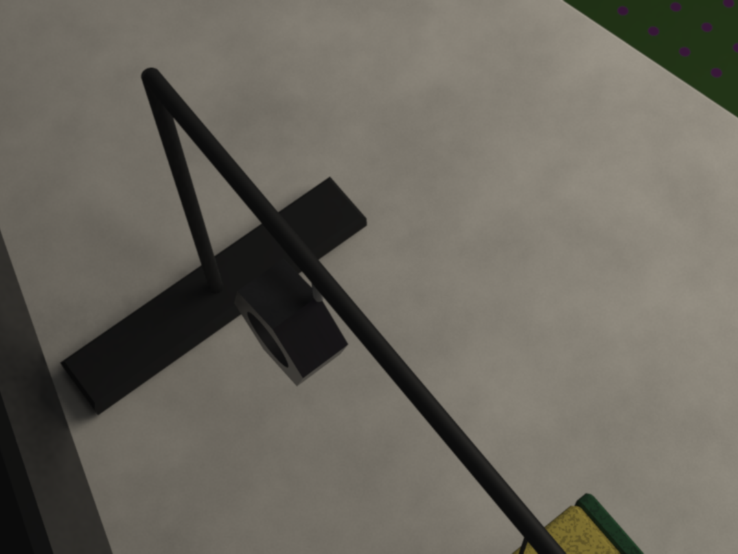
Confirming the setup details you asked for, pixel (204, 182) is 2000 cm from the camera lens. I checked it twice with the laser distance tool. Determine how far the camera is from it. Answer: About 70.1 cm, going by the photo. Is 2000 cm a typo?
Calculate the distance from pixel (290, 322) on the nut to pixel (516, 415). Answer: roughly 20.2 cm
